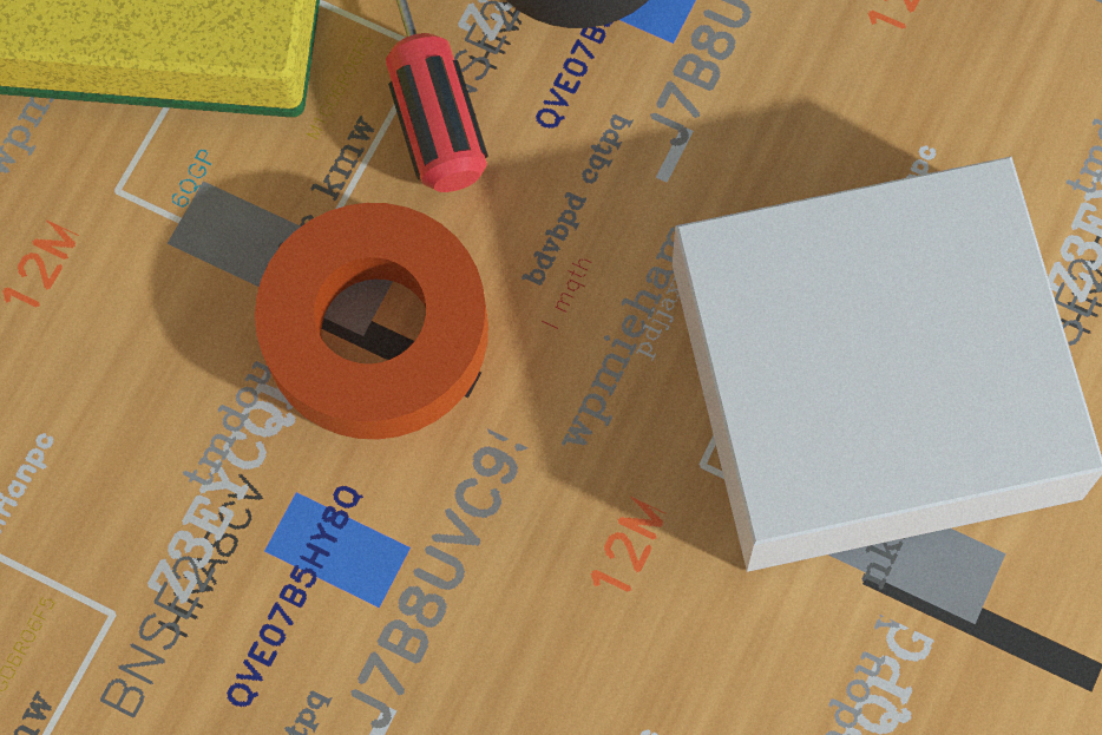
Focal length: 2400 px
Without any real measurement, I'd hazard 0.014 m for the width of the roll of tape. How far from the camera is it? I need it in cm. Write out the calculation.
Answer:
Real span ~ 6.5 cm
Edge pixels: (262, 352), (483, 289)
Span in the image = sqrt((483 - 262)**2 + (352 - 289)**2) = 230 px
Distance = focal length * real span / span in the image = 2400 * 6.5 / 230 = 67.8 cm
